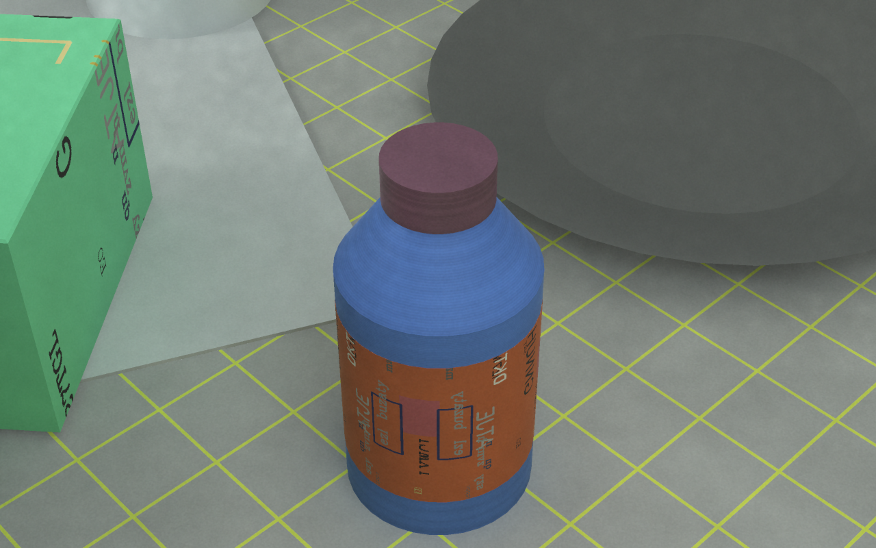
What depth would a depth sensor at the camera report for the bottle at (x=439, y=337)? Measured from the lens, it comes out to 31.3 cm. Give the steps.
Distance ≈ 31.3 cm, as given
Answer: 31.3 cm
